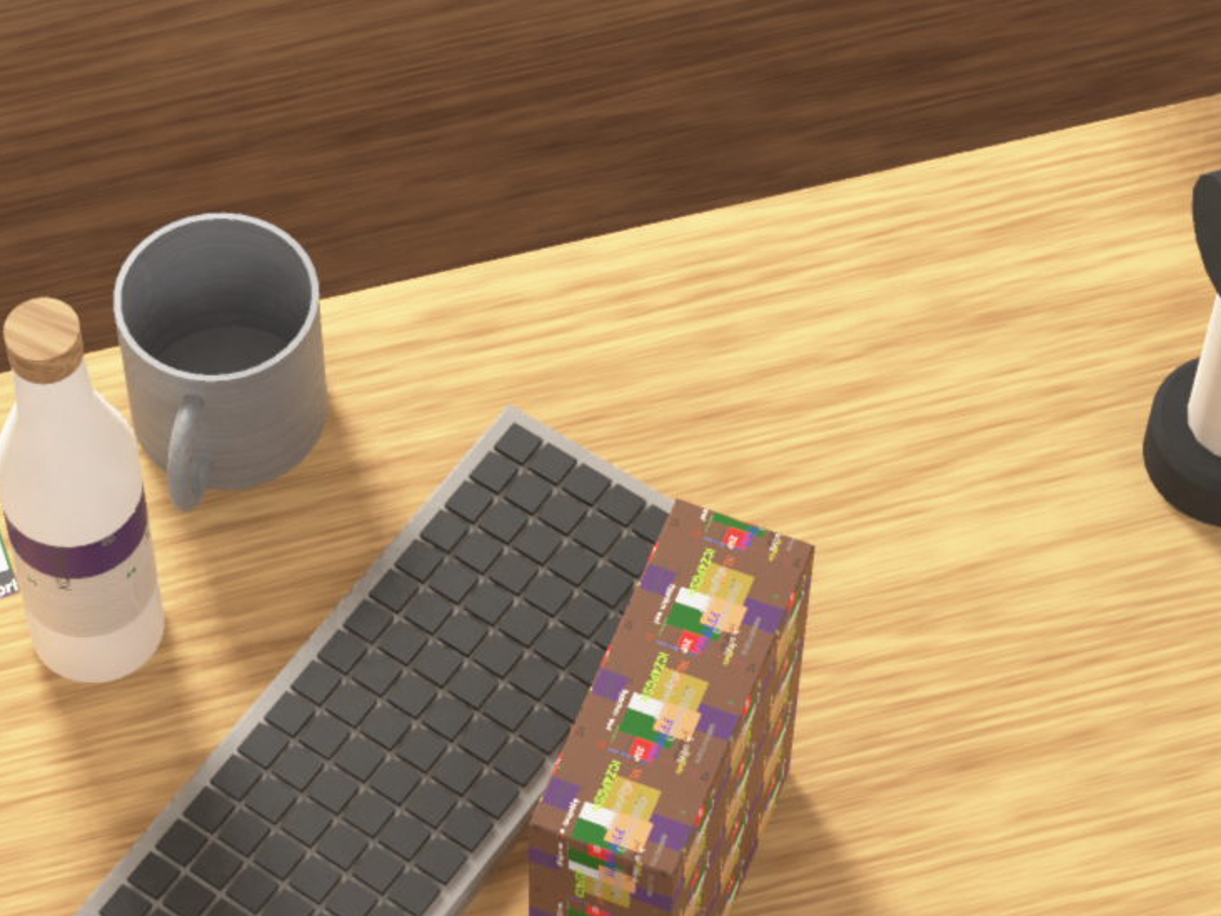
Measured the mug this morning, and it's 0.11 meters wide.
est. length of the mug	0.16 meters
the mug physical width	0.11 meters
